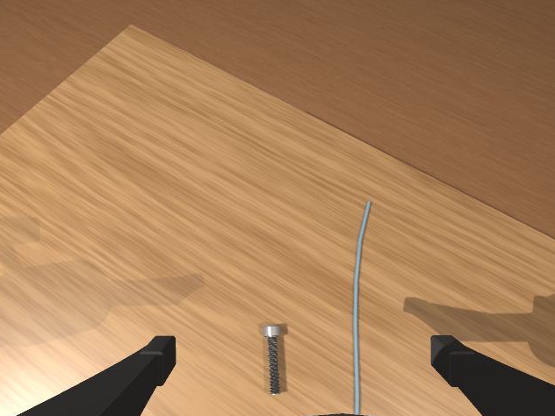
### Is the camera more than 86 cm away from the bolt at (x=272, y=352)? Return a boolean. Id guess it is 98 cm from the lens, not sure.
False

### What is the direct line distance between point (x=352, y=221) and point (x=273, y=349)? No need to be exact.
Around 19 cm

